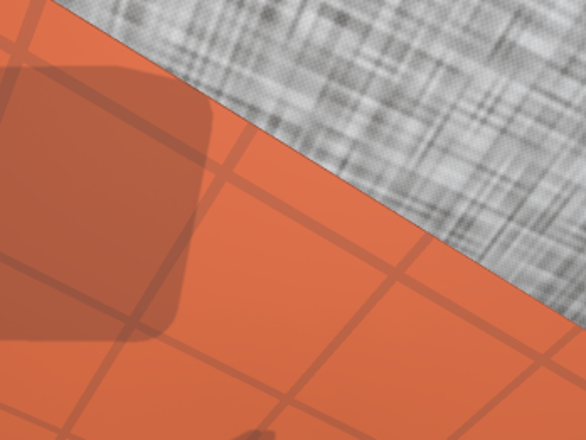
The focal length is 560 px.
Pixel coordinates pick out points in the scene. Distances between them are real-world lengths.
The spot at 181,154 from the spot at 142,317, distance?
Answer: Approx. 0.033 metres
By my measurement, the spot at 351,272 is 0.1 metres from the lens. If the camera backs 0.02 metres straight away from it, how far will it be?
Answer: 0.12 metres
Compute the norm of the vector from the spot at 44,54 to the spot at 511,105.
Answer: Approx. 0.071 metres
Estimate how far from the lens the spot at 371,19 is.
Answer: Approx. 0.084 metres
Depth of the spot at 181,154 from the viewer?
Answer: Approx. 0.09 metres
